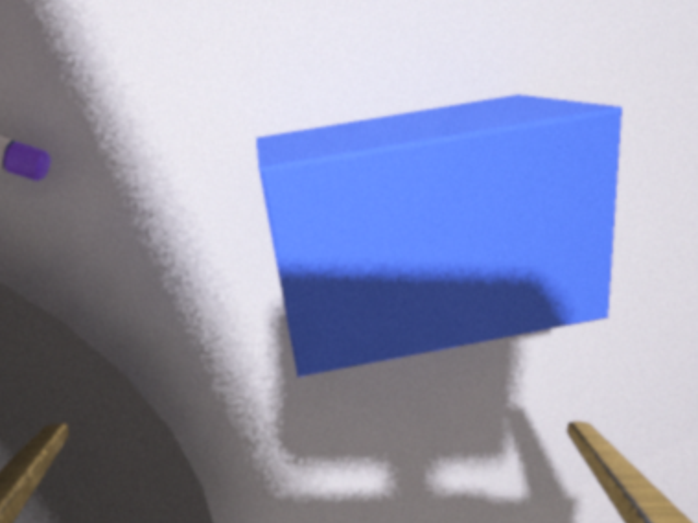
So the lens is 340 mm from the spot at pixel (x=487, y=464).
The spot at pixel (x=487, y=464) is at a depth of 340 mm.
